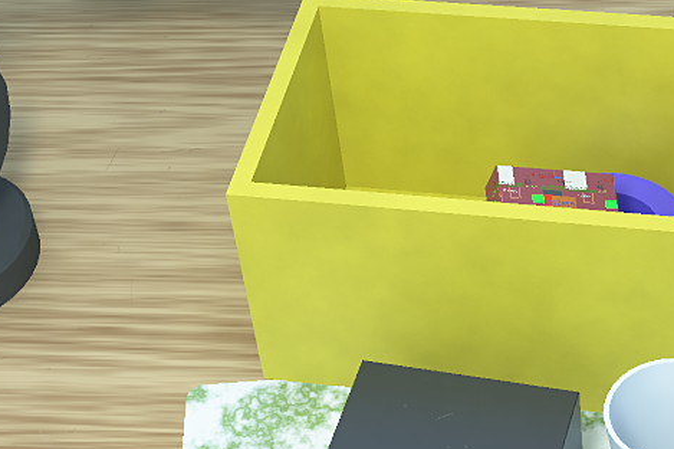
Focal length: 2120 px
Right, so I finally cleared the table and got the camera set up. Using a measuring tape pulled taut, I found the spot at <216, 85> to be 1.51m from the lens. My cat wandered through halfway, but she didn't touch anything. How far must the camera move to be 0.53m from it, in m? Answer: 0.98m
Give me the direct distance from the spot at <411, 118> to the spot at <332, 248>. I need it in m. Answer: 0.18m
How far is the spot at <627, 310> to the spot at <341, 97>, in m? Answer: 0.27m
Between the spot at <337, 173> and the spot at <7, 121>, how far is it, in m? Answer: 0.21m
